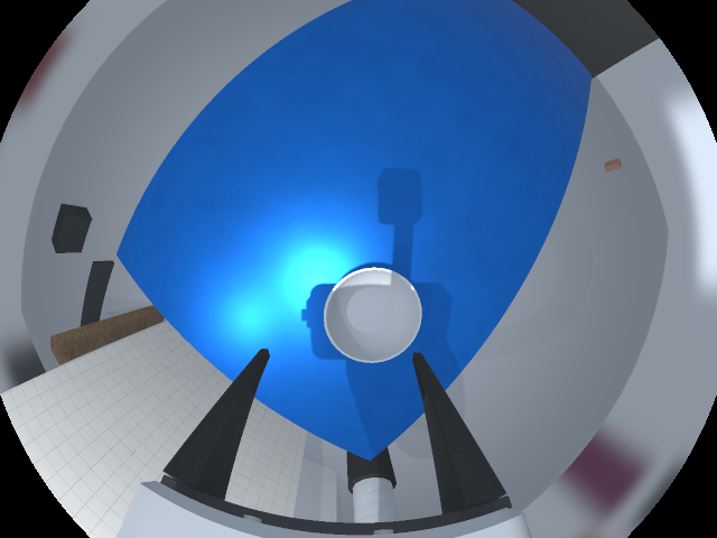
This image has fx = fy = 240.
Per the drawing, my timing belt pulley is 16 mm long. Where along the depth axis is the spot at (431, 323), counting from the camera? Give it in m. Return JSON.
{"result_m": 0.307}
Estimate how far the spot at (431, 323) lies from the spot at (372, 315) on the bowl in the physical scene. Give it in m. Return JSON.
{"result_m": 0.085}
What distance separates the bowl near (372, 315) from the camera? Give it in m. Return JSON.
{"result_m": 0.297}
